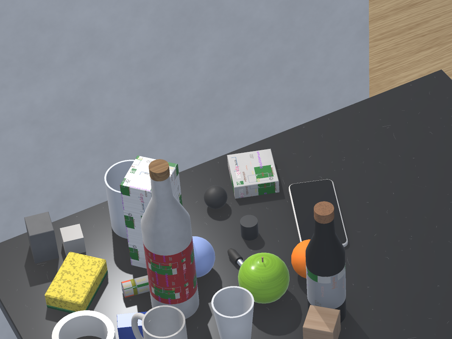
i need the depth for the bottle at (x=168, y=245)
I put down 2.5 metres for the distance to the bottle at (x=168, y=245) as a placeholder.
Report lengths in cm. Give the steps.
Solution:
True size: about 7.4 cm
Opposite edges: (143, 242), (192, 236)
Size in the image = sqrt((192 - 143)^2 + (242 - 236)^2) = 49 px
Focal length: about 1680 px
Distance from the camera = focal length * true size / size in the image = 1680 * 7.4 / 49 = 253.7 cm
